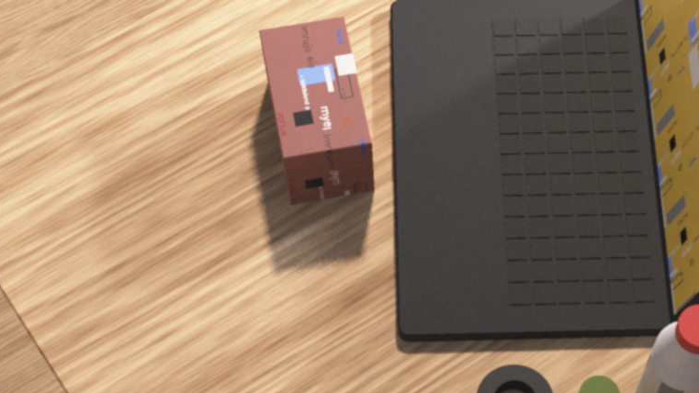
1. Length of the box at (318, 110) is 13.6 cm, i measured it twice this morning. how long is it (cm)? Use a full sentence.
The true length of the box at (318, 110), not its pixel size, is 13.6 cm.
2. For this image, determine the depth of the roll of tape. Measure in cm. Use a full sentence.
The roll of tape sits 98.1 cm from the camera.
